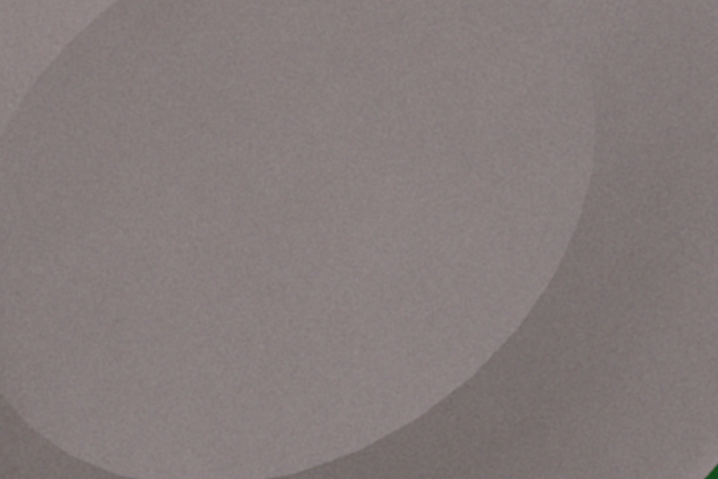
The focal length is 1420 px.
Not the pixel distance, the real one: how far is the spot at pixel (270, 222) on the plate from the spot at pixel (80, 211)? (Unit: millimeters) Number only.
38
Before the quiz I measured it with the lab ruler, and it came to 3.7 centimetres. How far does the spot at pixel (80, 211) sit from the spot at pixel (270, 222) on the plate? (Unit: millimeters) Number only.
37
